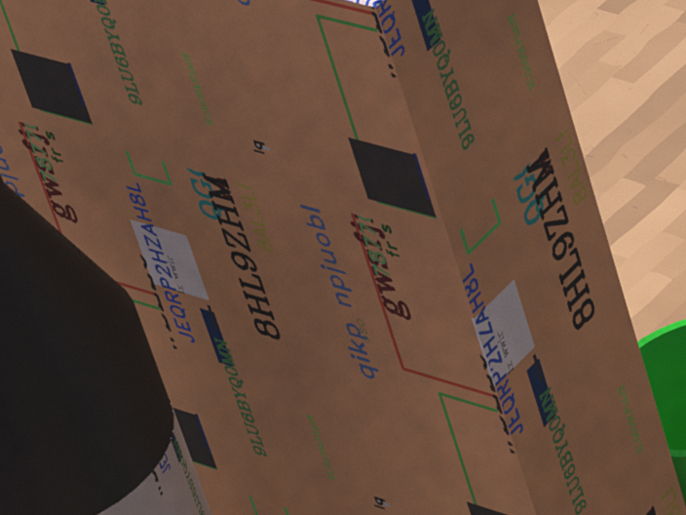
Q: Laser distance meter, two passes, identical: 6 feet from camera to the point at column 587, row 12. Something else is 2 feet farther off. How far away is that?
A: 8 feet.
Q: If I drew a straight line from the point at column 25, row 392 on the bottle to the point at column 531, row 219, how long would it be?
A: 0.5 feet.
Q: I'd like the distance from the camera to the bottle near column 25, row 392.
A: 4.5 feet.
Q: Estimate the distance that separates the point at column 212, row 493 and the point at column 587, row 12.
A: 1.2 feet.
